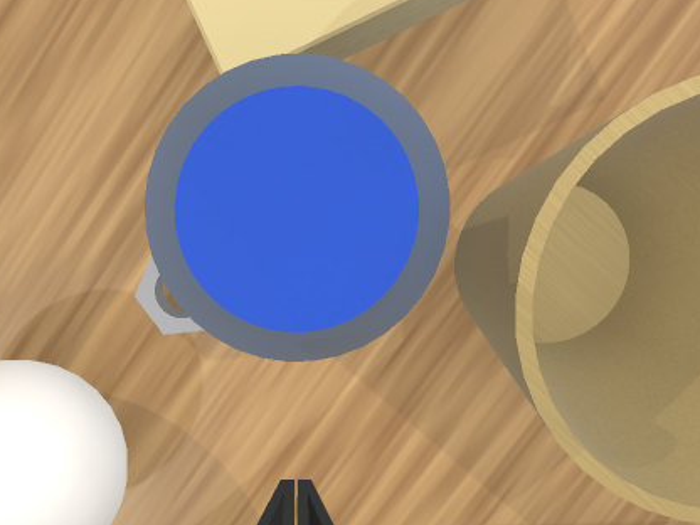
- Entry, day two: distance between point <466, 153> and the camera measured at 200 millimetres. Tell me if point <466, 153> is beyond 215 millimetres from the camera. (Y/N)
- N
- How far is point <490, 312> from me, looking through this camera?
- 137 millimetres
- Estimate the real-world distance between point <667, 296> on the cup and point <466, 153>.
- 61 millimetres
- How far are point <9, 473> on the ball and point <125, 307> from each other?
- 61 millimetres
